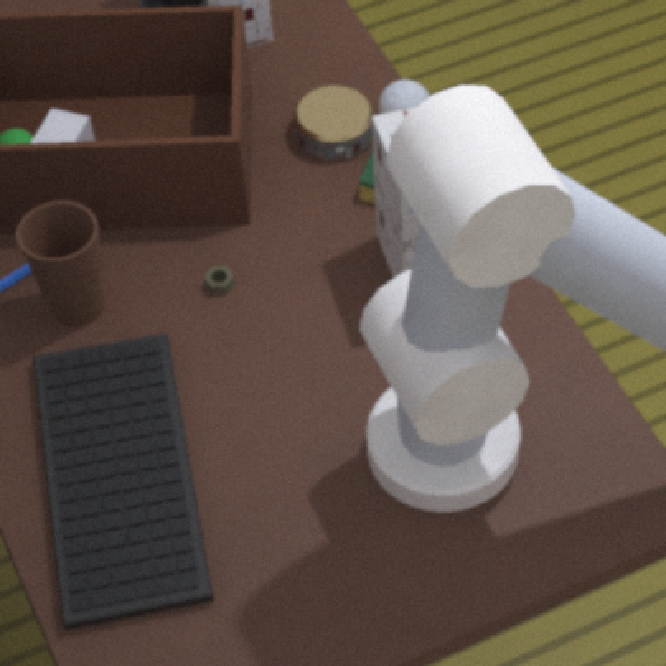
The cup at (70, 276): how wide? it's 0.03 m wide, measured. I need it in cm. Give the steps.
Physical size ≈ 3.0 cm (as stated)
Answer: 3.0 cm
